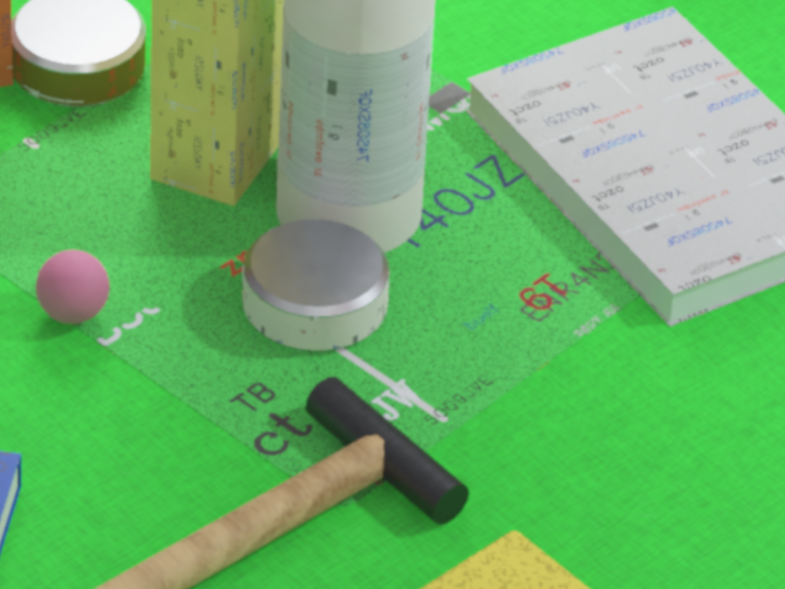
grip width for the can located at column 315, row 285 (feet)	0.3
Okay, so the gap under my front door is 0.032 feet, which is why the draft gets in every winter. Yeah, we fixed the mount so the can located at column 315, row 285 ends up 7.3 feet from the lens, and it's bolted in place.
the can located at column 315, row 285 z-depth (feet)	7.3
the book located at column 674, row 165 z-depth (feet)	7.7
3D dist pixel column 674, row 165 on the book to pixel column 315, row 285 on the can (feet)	0.8
